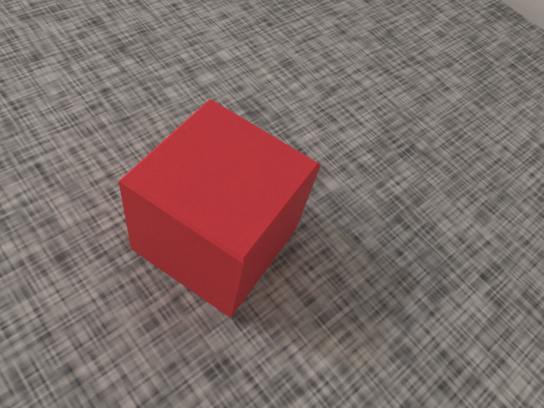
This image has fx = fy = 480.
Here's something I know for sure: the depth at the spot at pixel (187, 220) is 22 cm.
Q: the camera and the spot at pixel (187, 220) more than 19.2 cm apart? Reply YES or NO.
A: YES
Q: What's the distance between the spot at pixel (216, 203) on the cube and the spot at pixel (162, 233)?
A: From the spot at pixel (216, 203) on the cube to the spot at pixel (162, 233) it is 3.5 cm.
